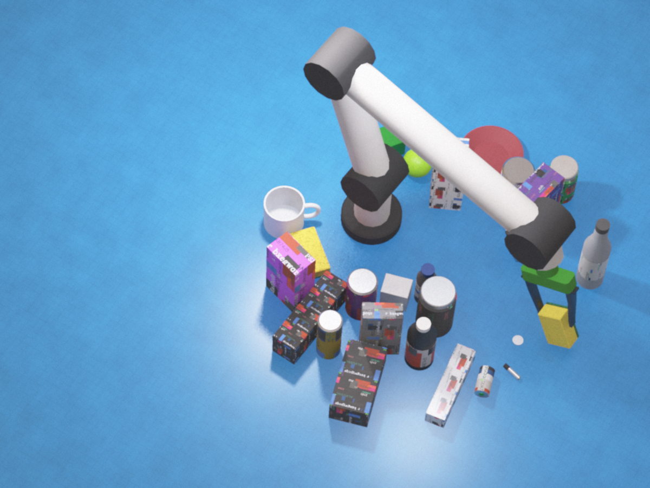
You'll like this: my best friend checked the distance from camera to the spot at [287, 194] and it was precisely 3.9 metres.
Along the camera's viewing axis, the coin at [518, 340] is 3.8 metres out.
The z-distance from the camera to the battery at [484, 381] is 3.8 metres.
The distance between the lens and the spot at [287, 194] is 3.9 metres.
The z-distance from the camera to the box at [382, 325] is 3.7 metres.
